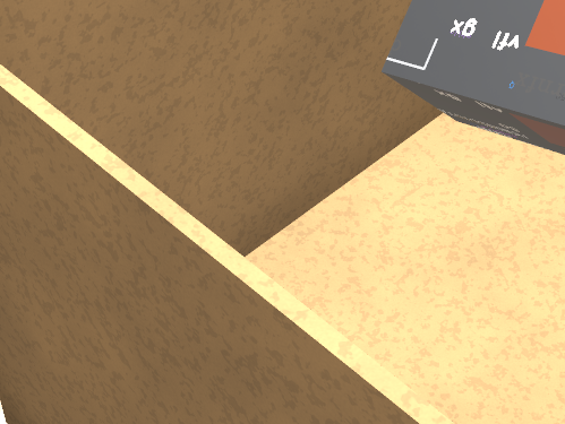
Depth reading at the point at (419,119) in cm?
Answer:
Depth: 63.7 centimeters.
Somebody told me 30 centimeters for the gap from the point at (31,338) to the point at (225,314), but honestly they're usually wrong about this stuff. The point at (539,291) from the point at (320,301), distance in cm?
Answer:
That's roughly 10.1 centimeters.
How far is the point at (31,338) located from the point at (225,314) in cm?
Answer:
I get 15 centimeters.
